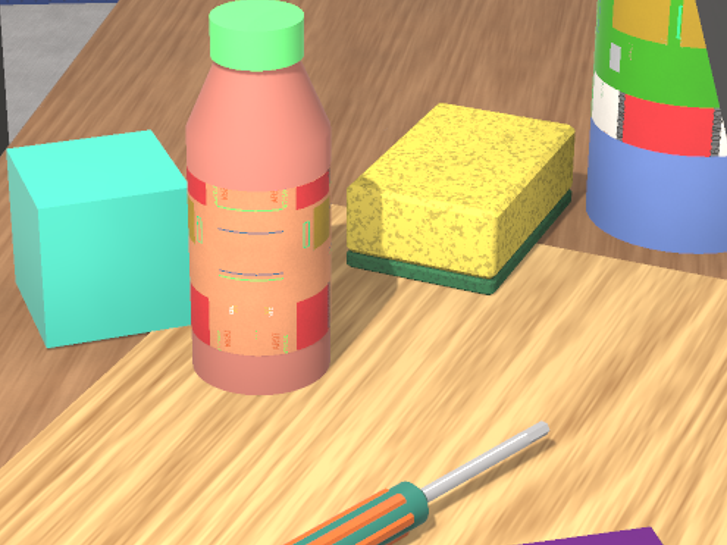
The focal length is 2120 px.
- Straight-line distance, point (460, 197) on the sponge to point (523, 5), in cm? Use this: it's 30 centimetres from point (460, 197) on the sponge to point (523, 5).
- 30 cm
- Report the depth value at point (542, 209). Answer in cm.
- 78.8 cm
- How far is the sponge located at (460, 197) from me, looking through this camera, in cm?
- 74.9 cm
